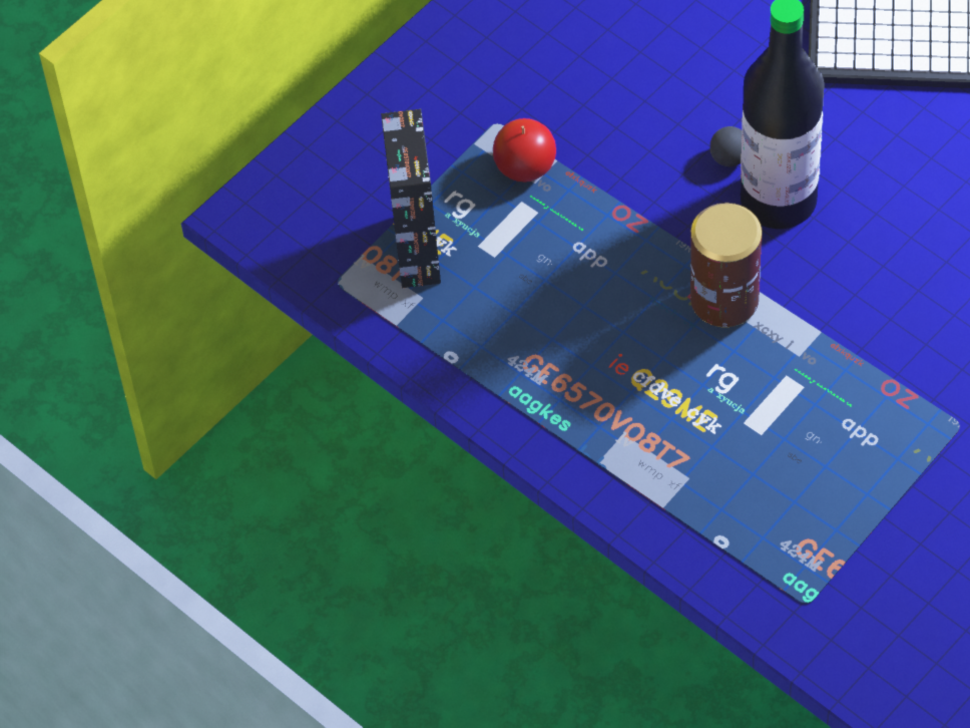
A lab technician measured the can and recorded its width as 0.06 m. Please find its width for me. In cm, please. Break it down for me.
Actual size ~ 6.0 cm, as given
Answer: 6.0 cm
